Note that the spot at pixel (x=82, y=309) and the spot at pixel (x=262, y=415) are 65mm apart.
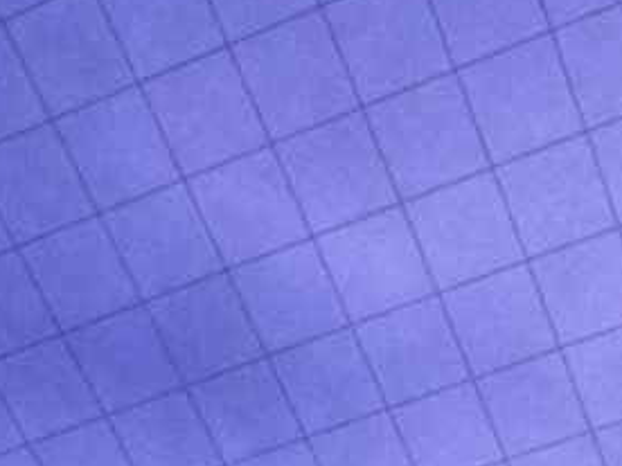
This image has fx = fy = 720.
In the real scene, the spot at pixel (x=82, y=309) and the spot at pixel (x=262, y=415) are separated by 65mm, point to point.
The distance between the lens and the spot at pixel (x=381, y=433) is 231mm.
